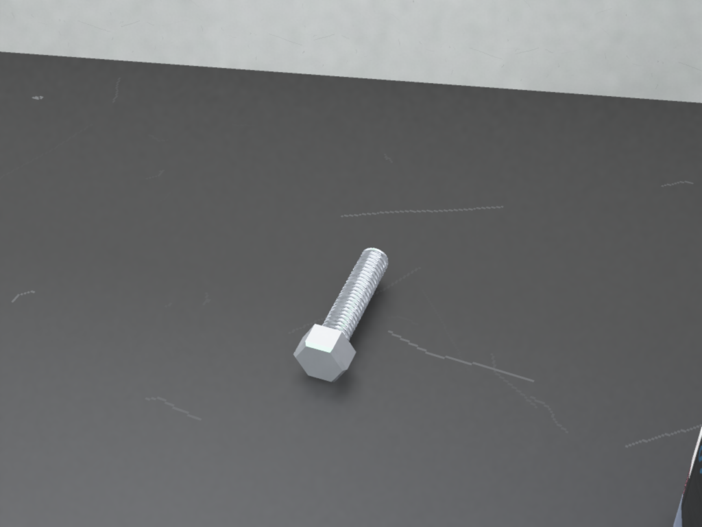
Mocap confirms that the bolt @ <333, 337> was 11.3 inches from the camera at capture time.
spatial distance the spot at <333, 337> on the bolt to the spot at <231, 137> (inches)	4
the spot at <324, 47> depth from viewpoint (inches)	15
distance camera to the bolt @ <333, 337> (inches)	11.3
